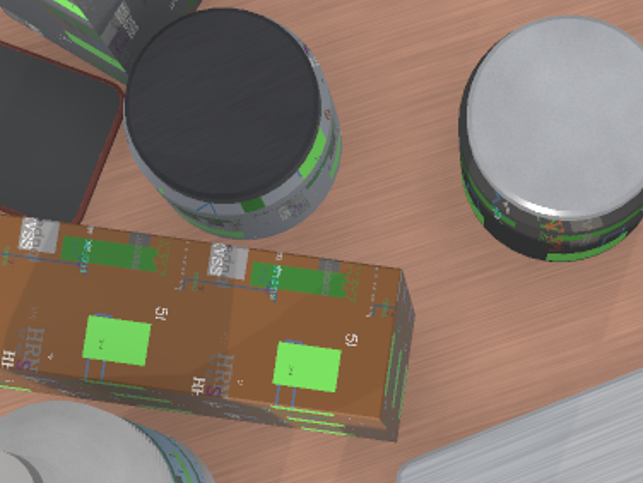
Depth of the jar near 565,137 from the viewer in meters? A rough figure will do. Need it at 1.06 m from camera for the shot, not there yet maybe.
0.9
